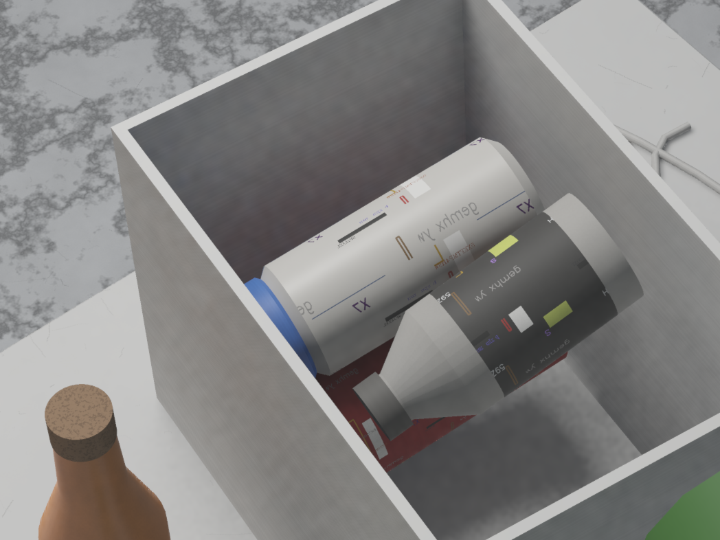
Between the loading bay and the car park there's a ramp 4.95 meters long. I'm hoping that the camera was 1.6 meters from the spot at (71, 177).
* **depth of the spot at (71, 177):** 2.59 meters.
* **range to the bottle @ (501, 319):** 1.35 meters.
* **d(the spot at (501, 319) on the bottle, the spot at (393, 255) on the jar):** 0.09 meters.
